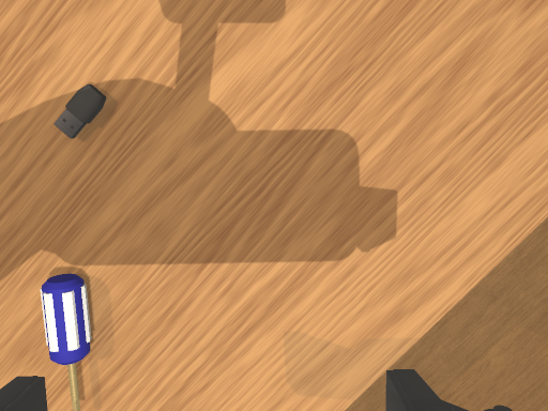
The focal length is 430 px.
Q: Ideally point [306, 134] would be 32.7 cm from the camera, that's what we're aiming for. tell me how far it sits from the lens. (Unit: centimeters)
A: 24.6 cm
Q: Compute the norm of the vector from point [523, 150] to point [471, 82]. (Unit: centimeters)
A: 5 cm
